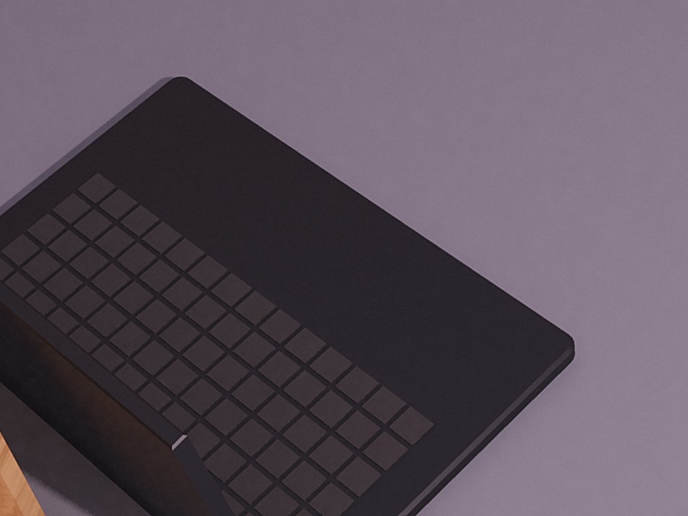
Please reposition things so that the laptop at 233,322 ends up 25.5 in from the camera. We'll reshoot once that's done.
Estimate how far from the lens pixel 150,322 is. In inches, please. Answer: ~36.1 in.
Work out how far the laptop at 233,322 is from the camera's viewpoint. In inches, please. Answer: ~35.9 in.
